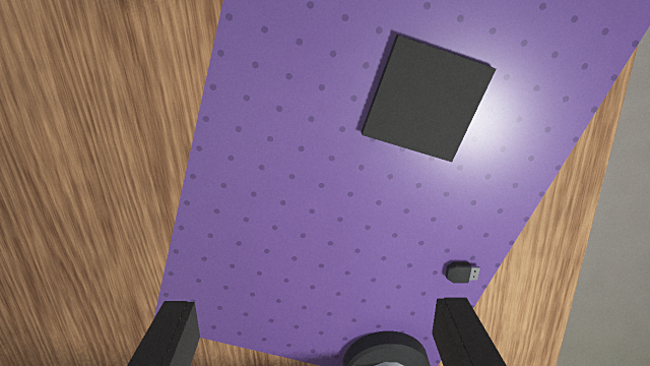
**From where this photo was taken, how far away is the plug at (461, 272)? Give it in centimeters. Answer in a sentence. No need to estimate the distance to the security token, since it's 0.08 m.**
The depth is 38 cm.

